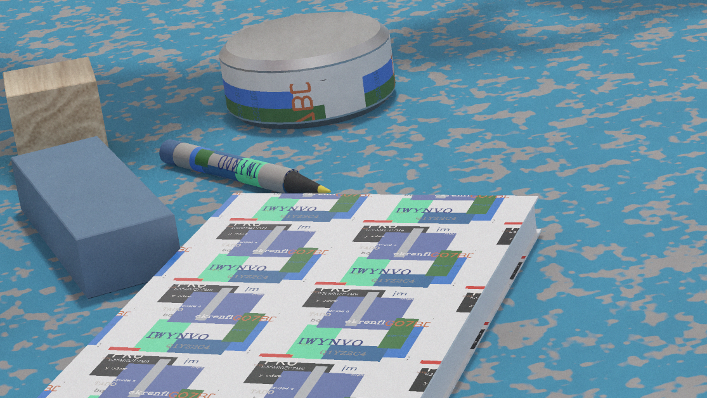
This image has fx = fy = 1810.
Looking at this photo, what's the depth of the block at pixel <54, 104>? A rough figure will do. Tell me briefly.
Approximately 33 inches.
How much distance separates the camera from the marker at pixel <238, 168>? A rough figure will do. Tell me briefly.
32 inches, roughly.
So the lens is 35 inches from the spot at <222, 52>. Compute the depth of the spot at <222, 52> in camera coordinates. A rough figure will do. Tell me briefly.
35 inches from the camera.
